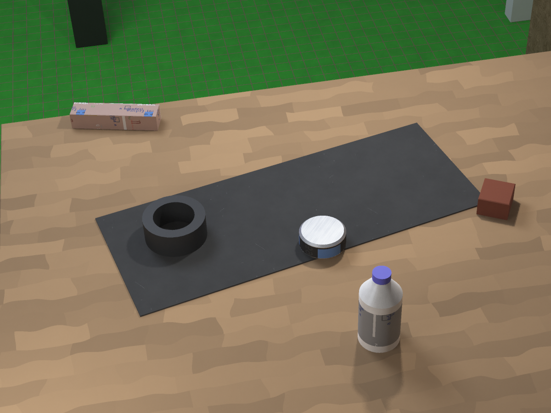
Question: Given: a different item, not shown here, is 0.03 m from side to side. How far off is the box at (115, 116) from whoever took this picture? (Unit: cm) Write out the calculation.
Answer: Real size ≈ 5.4 cm
Opposite edges: (114, 129), (115, 103)
Apparent size = sqrt((115 - 114)^2 + (129 - 103)^2) = 26 px
Focal length ≈ 1070 px
Depth = focal length * real size / apparent size = 1070 * 5.4 / 26 = 222.2 cm
